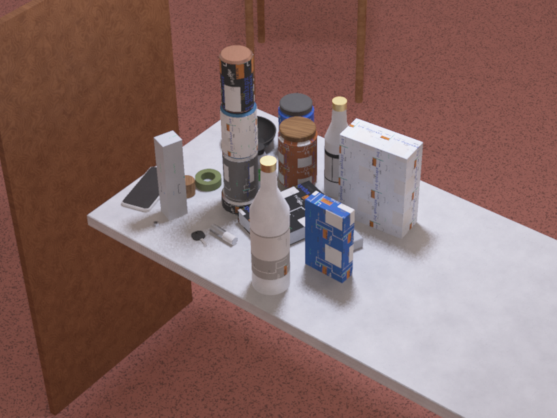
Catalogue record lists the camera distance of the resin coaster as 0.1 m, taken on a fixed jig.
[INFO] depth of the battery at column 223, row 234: 2.5 m.
